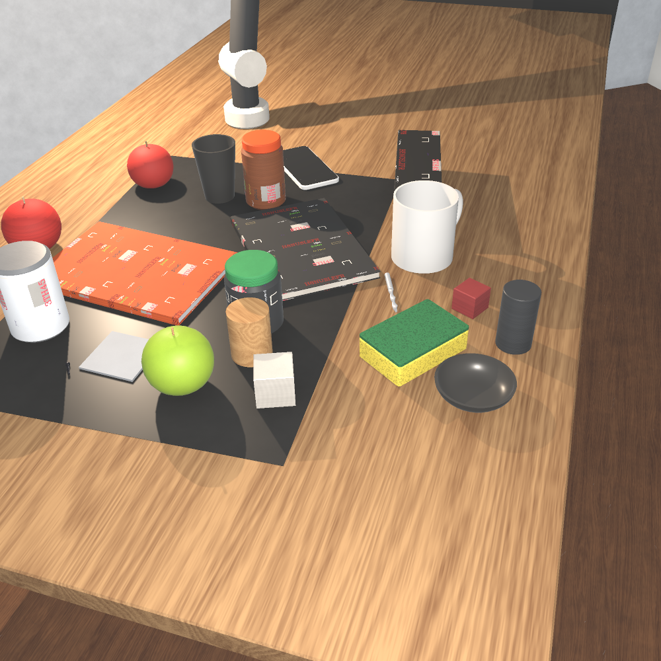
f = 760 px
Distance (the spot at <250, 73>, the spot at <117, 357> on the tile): 706 mm
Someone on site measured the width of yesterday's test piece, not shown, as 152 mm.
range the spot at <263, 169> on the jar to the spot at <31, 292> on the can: 412 mm
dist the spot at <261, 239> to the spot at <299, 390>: 324 mm
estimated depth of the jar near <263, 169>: 1171 mm
